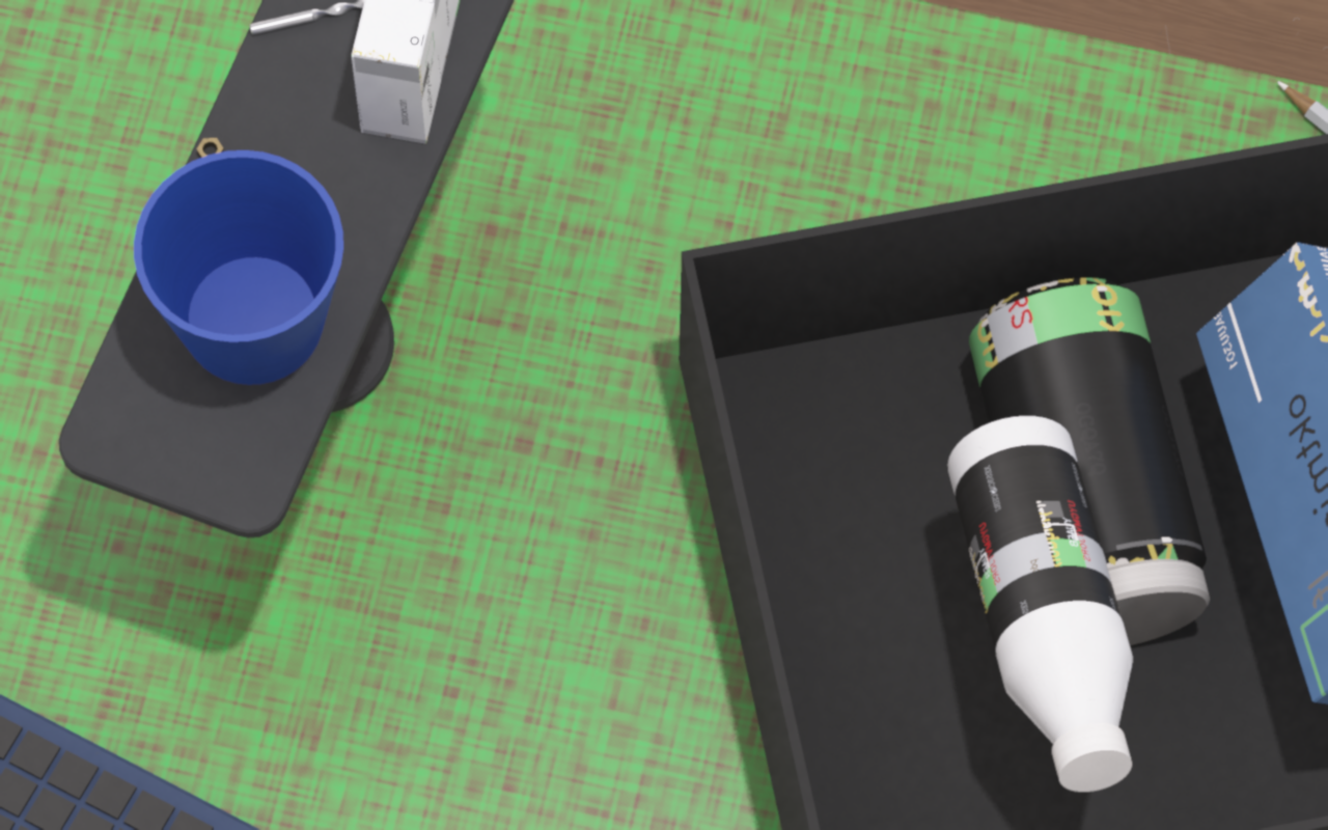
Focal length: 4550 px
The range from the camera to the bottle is 1.86 m.
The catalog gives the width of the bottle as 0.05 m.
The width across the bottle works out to 0.05 m.
